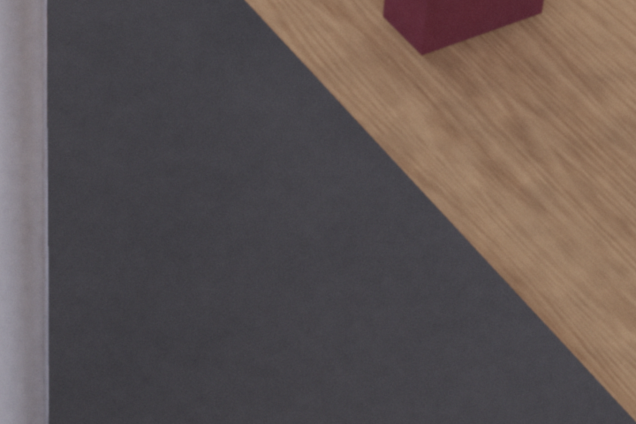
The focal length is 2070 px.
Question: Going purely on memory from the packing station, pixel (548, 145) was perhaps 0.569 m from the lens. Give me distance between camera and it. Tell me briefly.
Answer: I'd say 2.658 m.

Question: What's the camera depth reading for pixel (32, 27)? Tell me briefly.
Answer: 0.731 m.

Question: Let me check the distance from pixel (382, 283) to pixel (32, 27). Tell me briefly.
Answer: They're about 0.548 m apart.

